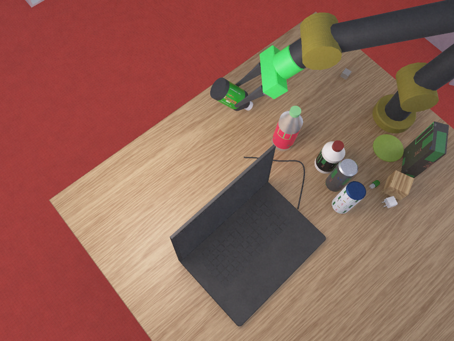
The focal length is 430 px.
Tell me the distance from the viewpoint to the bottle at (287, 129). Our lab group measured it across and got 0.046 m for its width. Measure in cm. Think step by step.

Physical size ≈ 4.6 cm (as stated)
Edge pixels: (278, 123), (298, 133)
Size in the image = √((298 − 278)² + (133 − 123)²) = 22 px
Distance from the camera = focal length × physical size ÷ size in the image = 430 × 4.6 ÷ 22 = 89.9 cm
